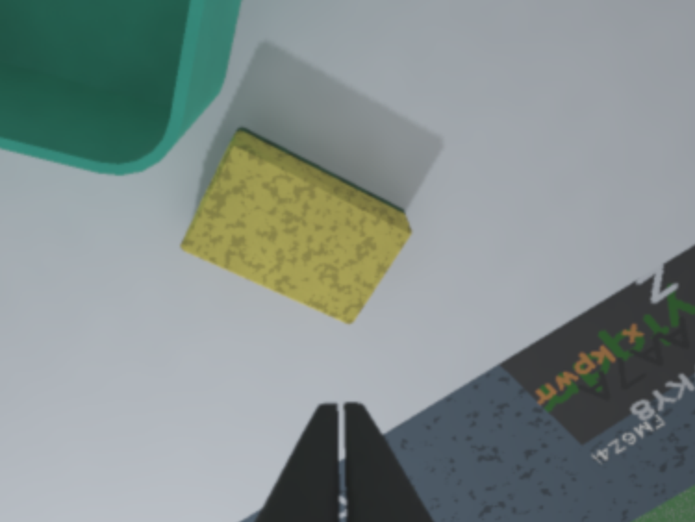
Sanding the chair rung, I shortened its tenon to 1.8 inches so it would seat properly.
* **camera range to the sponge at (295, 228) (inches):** 9.2
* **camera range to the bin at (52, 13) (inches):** 8.3
